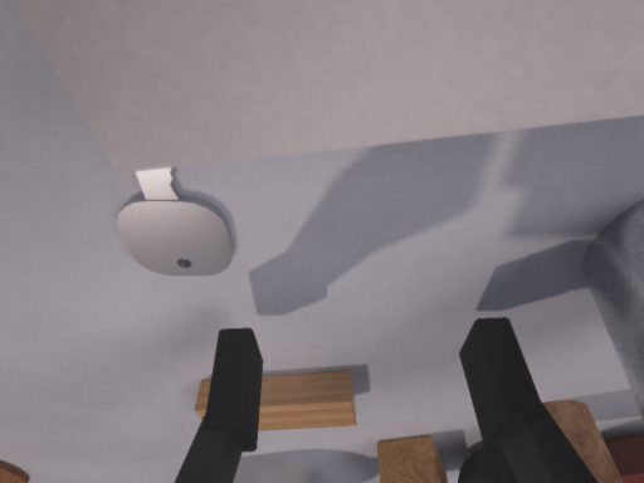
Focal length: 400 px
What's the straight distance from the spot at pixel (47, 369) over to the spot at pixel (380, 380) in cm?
Close to 13.5 cm.
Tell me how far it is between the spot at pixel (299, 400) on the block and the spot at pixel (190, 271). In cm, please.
Somewhere around 7.3 cm.
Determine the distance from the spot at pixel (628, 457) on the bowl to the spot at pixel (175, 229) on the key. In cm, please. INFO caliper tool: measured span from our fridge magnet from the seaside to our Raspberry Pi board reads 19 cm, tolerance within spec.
Around 23.3 cm, point to point.
